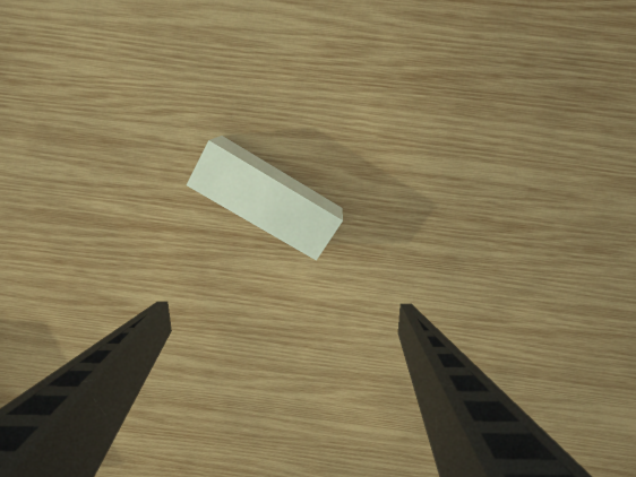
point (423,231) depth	8 in
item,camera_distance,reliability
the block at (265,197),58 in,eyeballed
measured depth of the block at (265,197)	7 in
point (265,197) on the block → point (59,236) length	5 in
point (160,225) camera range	9 in
